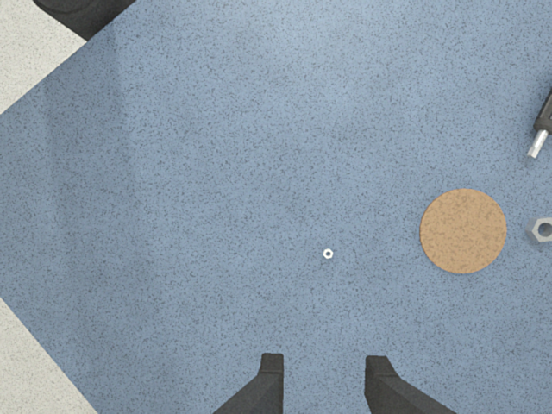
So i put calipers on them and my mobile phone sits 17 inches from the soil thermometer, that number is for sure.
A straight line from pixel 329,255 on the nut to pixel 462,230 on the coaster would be 6 inches long.
